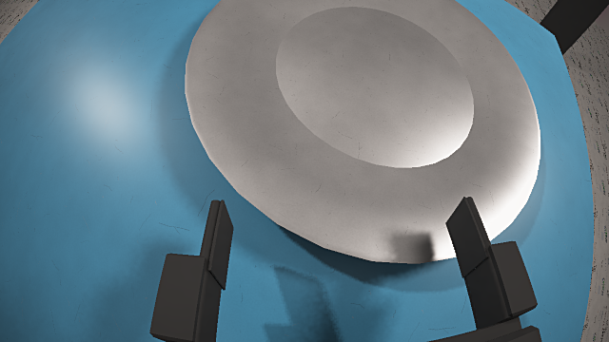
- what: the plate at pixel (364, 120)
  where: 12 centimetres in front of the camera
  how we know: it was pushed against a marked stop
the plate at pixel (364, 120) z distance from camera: 12 centimetres
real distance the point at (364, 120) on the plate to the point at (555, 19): 154 centimetres
